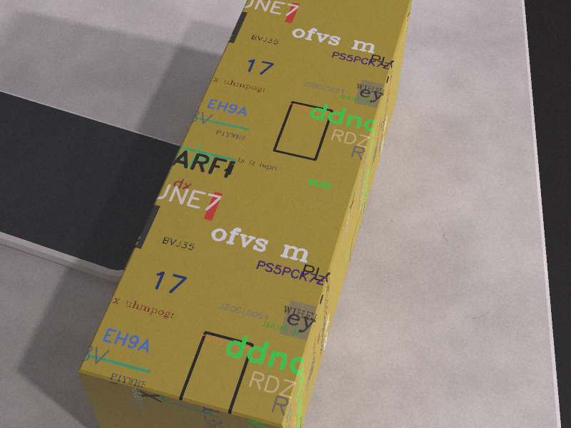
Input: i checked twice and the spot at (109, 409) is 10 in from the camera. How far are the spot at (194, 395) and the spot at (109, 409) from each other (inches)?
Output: 1.3
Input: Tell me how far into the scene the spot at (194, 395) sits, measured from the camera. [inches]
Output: 9.2
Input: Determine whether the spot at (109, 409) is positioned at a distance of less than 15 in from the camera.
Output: Yes
